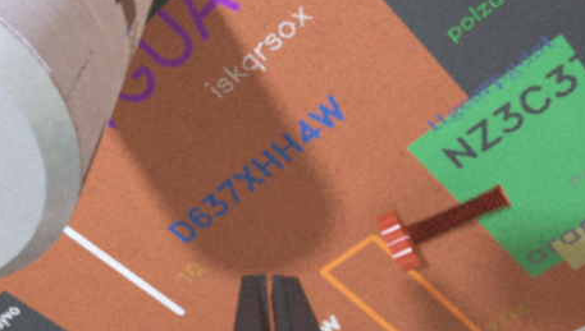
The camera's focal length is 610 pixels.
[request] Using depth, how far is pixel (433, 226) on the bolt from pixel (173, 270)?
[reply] 11 cm.
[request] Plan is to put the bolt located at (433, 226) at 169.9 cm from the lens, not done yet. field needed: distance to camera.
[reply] 24.4 cm.
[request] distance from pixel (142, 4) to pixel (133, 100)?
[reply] 8.3 cm.
